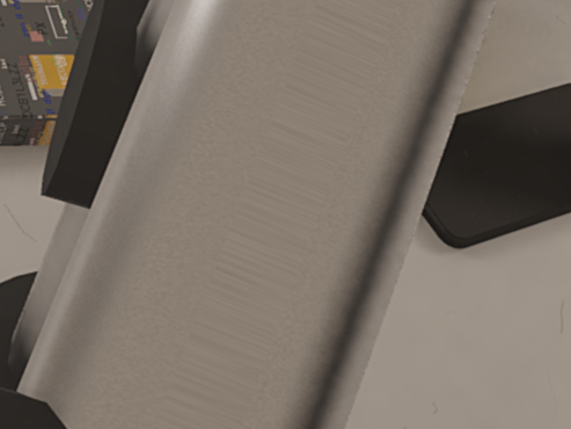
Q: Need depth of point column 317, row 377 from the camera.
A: about 0.359 metres
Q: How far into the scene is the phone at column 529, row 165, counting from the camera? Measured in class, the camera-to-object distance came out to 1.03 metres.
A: 1.03 metres
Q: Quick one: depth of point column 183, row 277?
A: about 0.354 metres
